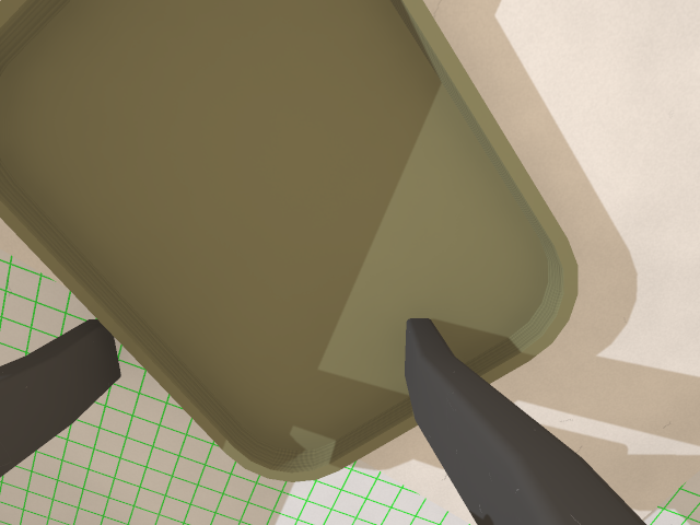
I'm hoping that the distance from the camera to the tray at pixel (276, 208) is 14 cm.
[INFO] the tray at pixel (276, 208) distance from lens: 11 cm
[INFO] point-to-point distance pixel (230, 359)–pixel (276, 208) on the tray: 5 cm
